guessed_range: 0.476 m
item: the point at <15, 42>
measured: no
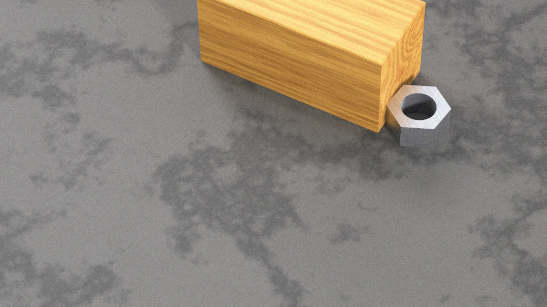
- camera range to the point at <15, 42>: 0.808 m
